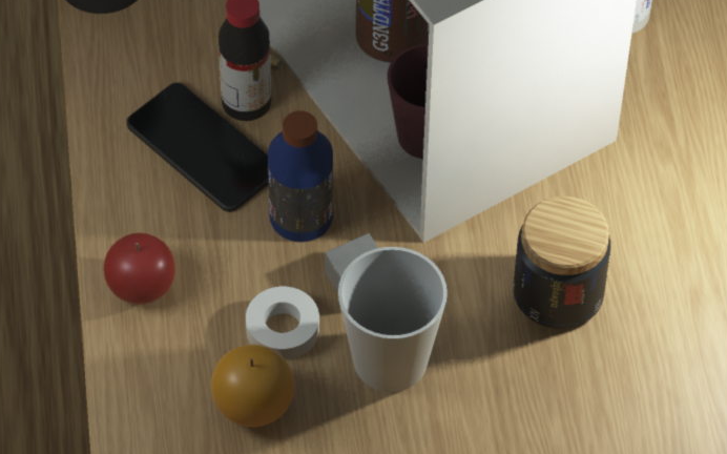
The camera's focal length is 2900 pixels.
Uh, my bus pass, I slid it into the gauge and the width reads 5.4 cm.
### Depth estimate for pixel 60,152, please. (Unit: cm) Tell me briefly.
Pixel 60,152 has a depth from the camera of 381 centimetres.

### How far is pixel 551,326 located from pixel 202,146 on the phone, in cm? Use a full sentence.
A straight line from pixel 202,146 on the phone to pixel 551,326 would be 37 centimetres long.

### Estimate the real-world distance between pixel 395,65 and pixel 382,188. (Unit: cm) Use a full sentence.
The segment joining pixel 395,65 and pixel 382,188 has a length of 12 centimetres.

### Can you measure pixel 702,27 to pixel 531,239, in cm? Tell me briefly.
Going straight from pixel 702,27 to pixel 531,239 covers 37 centimetres.

